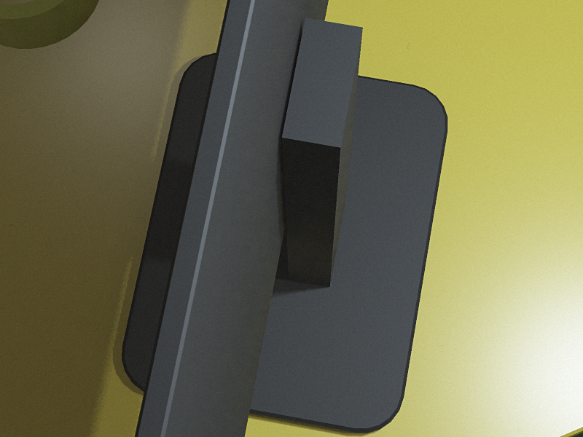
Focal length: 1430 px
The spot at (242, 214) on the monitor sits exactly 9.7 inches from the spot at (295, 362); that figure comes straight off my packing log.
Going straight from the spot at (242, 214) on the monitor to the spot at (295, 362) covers 9.7 inches.
